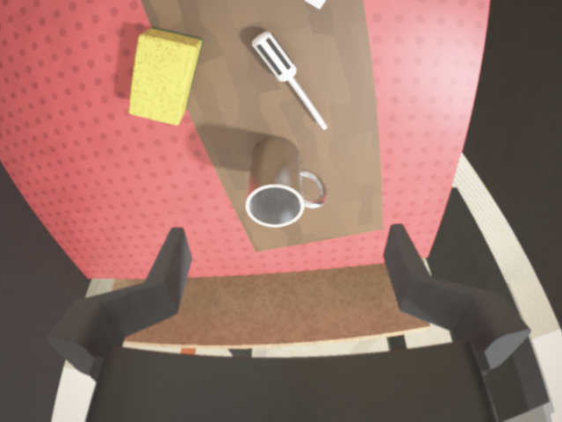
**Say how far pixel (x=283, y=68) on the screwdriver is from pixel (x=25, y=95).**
It comes to 37.9 centimeters.

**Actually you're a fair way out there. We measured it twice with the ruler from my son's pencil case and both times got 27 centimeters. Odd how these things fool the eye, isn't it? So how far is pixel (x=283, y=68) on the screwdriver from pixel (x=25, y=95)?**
The stated value is 27 centimeters.

